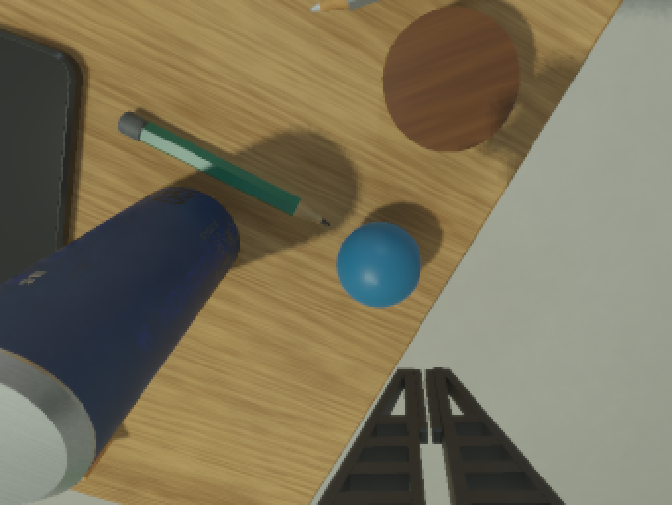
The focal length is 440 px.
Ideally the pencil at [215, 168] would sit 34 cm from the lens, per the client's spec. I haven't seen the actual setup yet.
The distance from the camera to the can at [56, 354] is 11.8 cm.
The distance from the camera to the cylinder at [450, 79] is 16.7 cm.
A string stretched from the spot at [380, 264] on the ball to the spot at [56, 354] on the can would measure 11.7 cm.
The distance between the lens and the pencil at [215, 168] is 21.3 cm.
